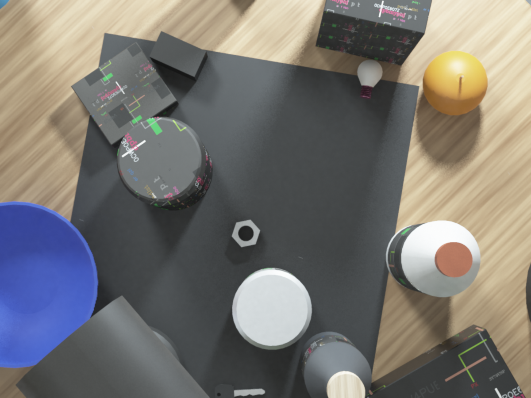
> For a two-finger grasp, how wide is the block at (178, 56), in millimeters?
32 mm, roughly.
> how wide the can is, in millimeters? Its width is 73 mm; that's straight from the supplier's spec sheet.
73 mm wide.
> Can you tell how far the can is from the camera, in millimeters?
935 mm.
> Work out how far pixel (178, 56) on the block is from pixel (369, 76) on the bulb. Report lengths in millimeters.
I get 196 mm.
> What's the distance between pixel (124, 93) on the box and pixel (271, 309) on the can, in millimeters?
Straight line: 274 mm.
